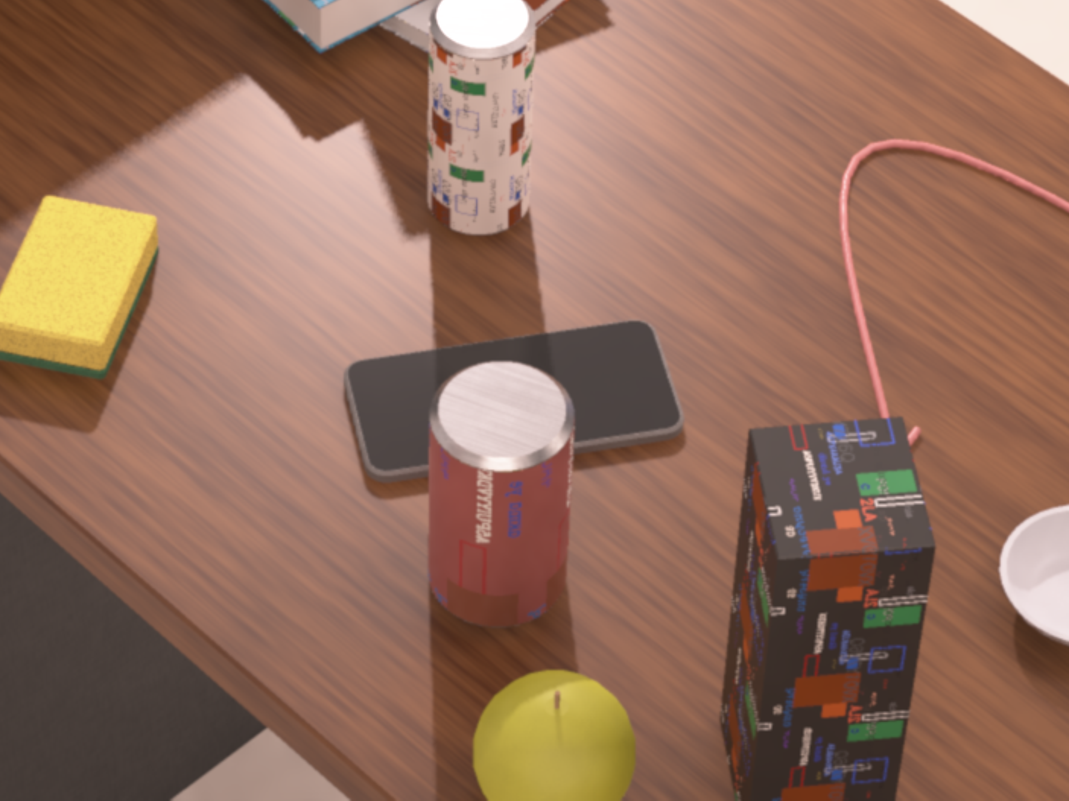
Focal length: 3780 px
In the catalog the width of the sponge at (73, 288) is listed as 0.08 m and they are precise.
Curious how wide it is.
0.08 m

